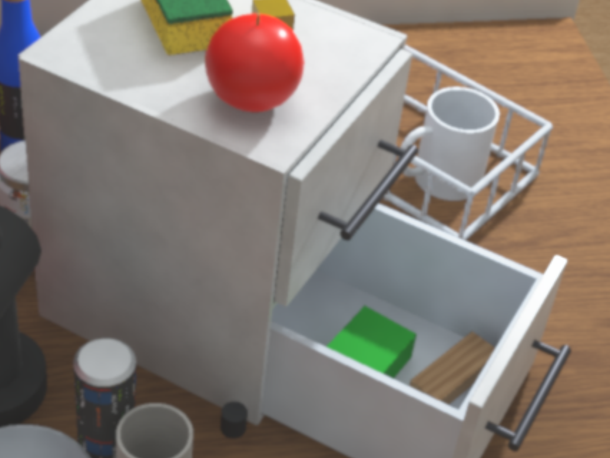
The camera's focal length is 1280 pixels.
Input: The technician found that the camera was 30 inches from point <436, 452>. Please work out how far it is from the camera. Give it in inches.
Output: From what you told me, 30 inches.
